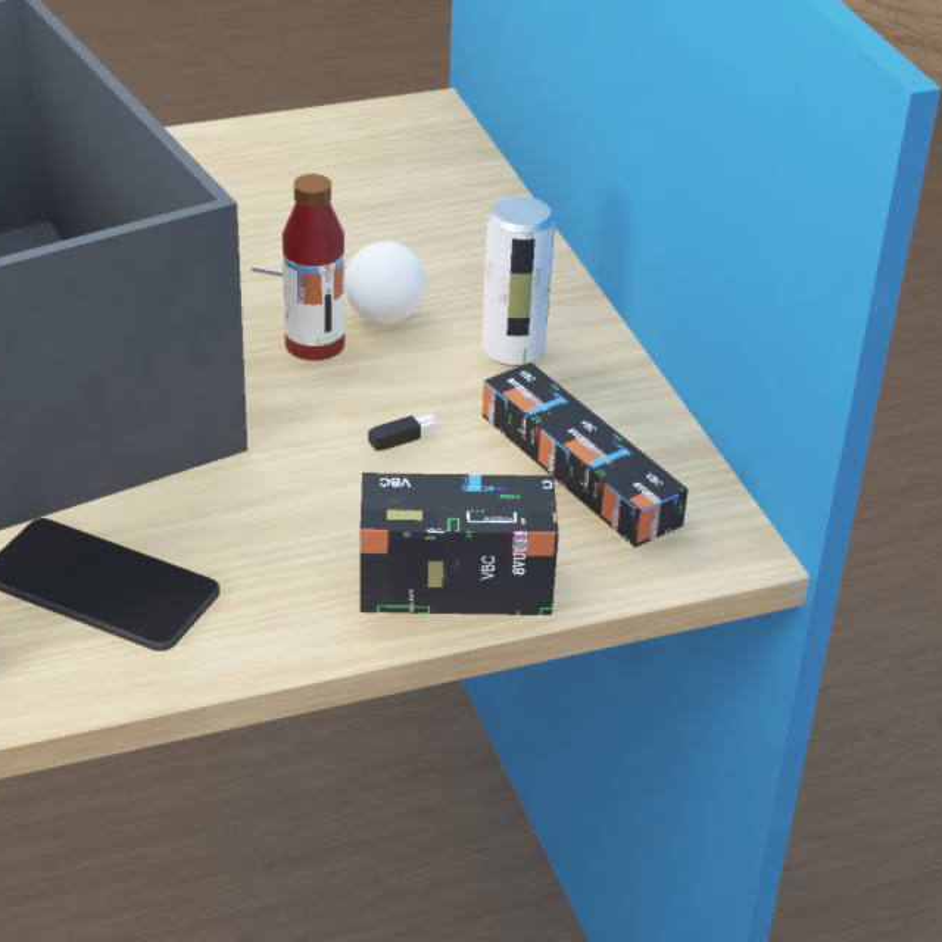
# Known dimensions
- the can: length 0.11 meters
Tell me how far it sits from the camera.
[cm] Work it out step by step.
Actual size = 11.0 cm (as stated)
Opposite edges: (513, 366), (522, 196)
Apparent size = sqrt((522 - 513)**2 + (366 - 196)**2) = 170 px
Focal length ~ 1960 px
Distance = focal length * actual size / apparent size = 1960 * 11.0 / 170 = 126.8 cm
